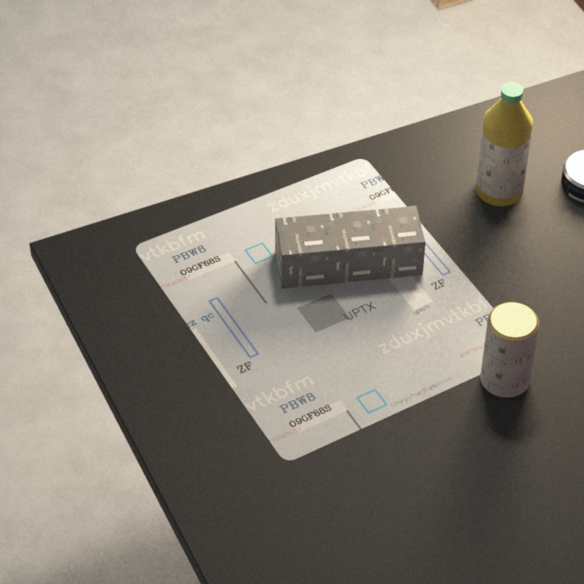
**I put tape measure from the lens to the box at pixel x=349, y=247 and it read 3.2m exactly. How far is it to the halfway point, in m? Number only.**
1.6

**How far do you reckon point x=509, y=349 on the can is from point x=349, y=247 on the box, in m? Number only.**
0.39

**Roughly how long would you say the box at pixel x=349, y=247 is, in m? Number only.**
0.27

